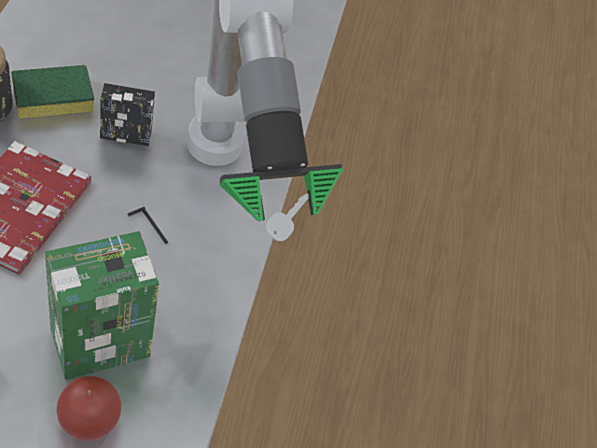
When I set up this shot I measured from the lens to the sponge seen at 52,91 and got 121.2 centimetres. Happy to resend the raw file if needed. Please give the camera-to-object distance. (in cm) That's 121.2 centimetres.
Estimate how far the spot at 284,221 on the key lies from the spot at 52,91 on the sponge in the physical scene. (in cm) Straight line: 50.7 centimetres.
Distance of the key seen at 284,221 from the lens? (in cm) The camera is 87.2 centimetres from the key seen at 284,221.
